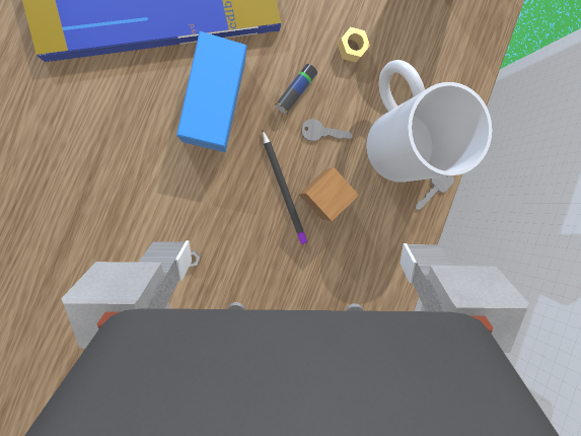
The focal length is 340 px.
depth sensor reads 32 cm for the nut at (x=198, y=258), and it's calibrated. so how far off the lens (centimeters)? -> 32 centimetres
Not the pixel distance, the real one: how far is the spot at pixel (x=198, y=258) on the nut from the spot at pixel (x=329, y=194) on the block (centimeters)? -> 13.4 centimetres
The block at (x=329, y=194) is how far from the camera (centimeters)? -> 30.9 centimetres
